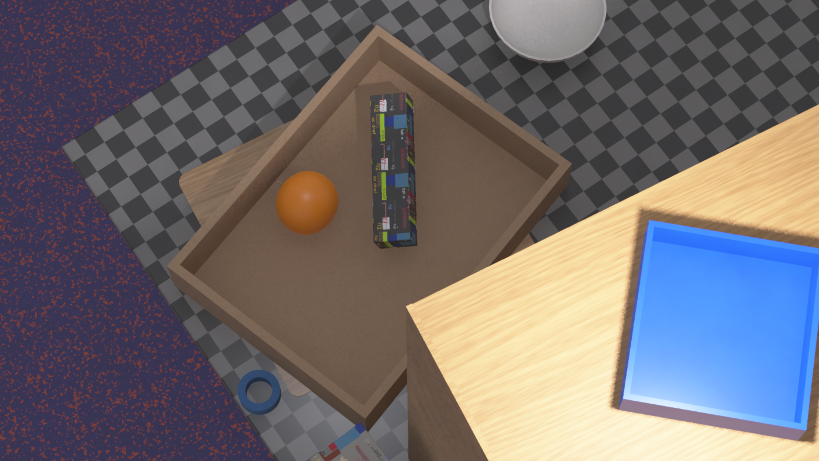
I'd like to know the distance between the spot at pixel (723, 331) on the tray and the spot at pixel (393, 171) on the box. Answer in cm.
72 centimetres

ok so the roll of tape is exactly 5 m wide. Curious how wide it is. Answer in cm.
It looks closer to 5 centimetres, so I'd double-check that 5 m.

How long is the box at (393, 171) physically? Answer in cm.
19 centimetres

